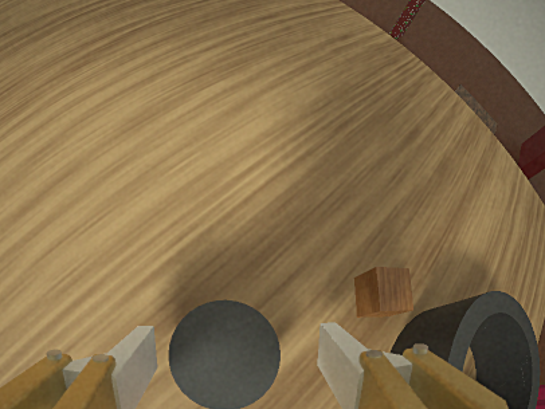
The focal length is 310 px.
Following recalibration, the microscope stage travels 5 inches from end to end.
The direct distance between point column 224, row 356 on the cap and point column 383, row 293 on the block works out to 3 inches.
